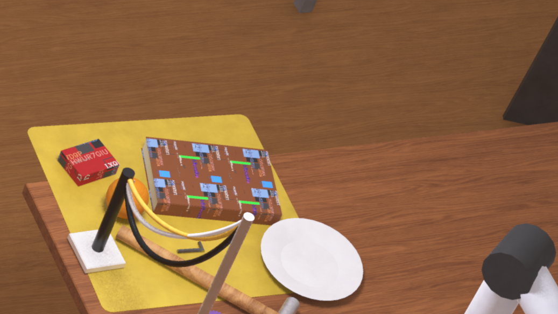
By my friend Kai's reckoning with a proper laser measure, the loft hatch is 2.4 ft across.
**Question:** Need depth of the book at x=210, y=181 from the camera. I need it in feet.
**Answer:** 13.3 ft

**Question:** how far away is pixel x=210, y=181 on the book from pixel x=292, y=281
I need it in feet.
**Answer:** 0.8 ft

